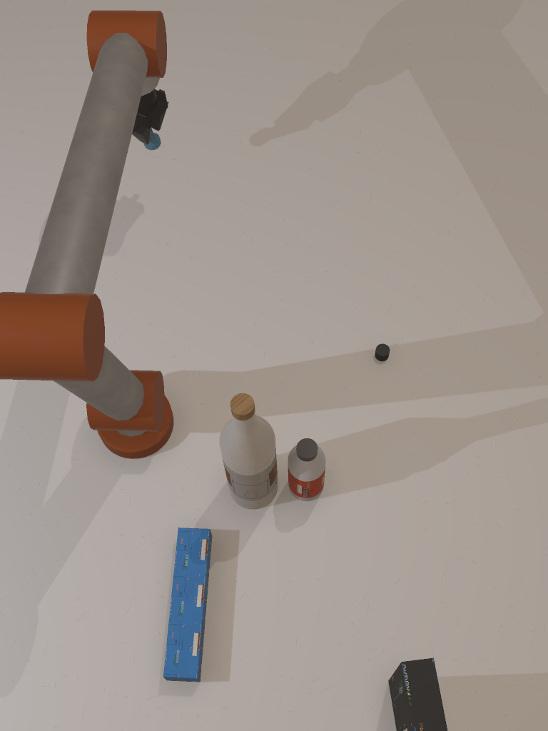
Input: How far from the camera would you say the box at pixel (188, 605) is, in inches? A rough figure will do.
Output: Approximately 48 inches.
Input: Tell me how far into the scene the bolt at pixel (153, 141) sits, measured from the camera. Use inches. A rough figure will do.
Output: Approximately 57 inches.
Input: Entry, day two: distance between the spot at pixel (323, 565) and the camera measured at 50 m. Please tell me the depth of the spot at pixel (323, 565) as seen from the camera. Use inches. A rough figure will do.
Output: That 50 m doesn't fit this picture. I'd estimate 50 inches.
